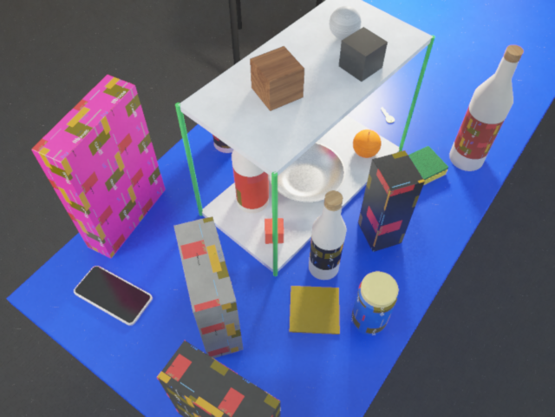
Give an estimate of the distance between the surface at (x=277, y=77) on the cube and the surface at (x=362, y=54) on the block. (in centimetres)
About 15.2 centimeters

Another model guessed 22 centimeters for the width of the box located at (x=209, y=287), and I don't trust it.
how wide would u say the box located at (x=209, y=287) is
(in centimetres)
About 6.4 centimeters

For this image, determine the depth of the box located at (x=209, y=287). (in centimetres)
About 79.5 centimeters

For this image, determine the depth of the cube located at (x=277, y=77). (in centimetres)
About 80.3 centimeters

